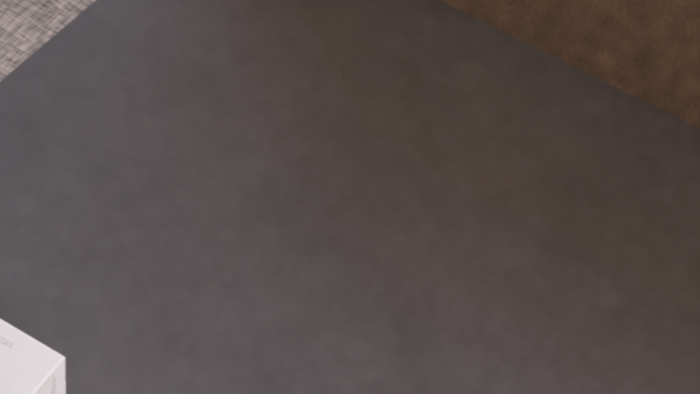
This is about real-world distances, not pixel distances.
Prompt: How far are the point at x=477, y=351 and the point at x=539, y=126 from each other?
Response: 208 mm

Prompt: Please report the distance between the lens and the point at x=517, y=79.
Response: 869 mm

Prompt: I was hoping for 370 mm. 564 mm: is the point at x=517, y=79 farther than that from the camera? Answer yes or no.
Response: Yes

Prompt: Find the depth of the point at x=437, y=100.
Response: 838 mm

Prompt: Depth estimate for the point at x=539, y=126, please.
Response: 841 mm

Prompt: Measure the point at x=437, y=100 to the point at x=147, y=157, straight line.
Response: 219 mm

